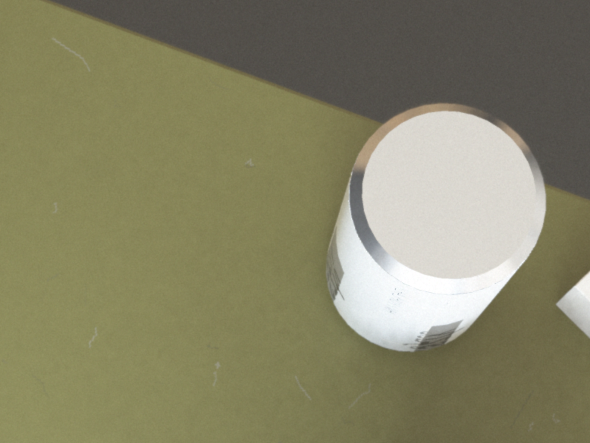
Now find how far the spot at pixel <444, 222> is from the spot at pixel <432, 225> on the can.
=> 0.004m or so.
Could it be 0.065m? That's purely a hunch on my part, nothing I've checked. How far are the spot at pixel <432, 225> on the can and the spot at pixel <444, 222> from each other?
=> They're about 0.004m apart.
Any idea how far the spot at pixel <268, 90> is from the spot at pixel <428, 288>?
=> It's about 0.168m.
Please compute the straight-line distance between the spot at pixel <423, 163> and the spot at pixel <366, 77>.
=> About 0.898m.
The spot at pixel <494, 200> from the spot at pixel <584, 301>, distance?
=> Around 0.105m.
